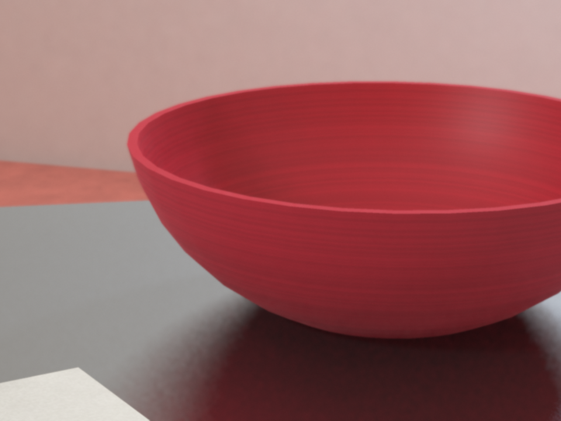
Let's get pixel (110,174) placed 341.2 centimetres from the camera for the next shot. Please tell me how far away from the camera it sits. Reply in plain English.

It's 364.7 centimetres away.

